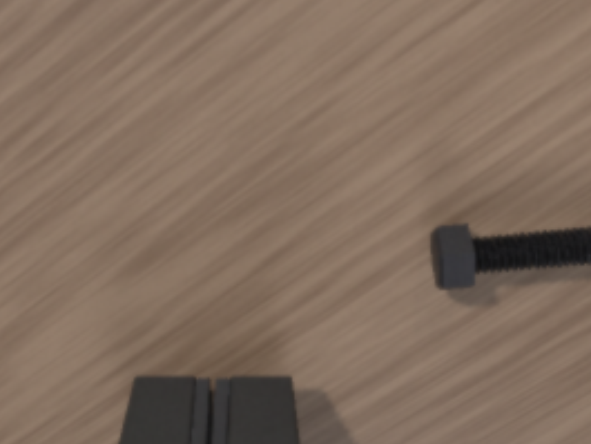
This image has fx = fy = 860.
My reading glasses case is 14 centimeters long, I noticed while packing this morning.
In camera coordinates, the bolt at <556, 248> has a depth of 13 centimeters.
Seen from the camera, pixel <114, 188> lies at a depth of 13 centimeters.
